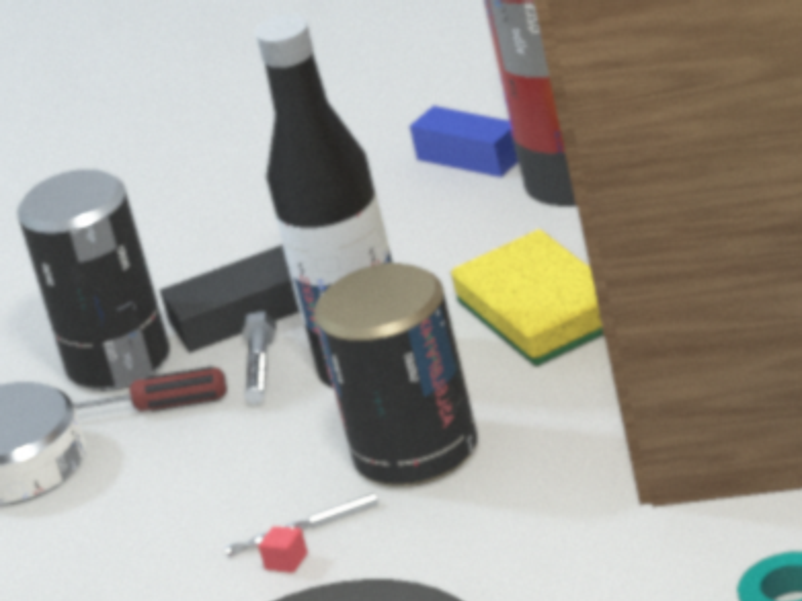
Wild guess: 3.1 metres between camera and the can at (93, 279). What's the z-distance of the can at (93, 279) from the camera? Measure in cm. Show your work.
Physical size ≈ 13.4 cm
Edge pixels: (62, 172), (127, 386)
Size in pixels = sqrt((127 - 62)^2 + (386 - 172)^2) = 224 px
Focal length ≈ 3990 px
Depth = focal length * physical size / size in pixels = 3990 * 13.4 / 224 = 238.7 cm
